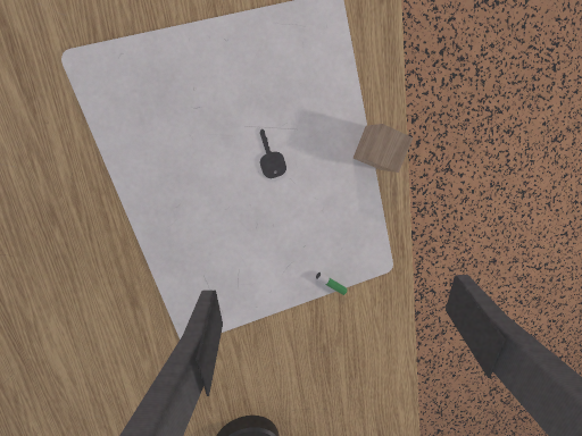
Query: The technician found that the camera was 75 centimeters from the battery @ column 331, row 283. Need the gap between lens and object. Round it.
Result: 75 centimeters
